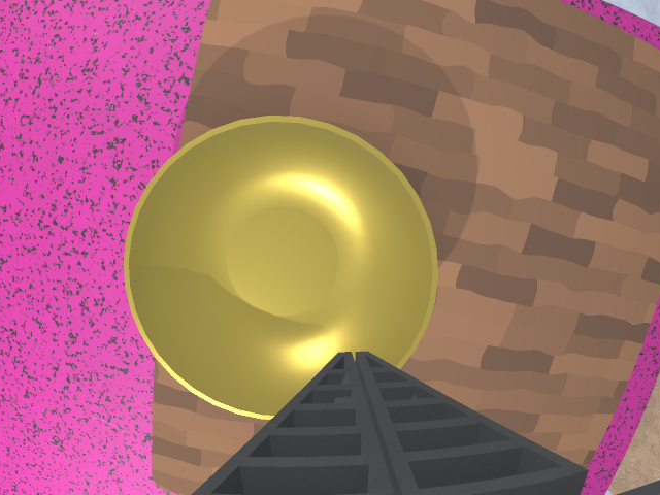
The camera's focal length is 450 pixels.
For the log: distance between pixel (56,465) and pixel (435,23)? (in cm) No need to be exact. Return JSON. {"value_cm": 43}
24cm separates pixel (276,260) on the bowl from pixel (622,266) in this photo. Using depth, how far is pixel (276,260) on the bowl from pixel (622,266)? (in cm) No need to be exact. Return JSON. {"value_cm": 24}
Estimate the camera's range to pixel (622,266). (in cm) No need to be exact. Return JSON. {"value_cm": 27}
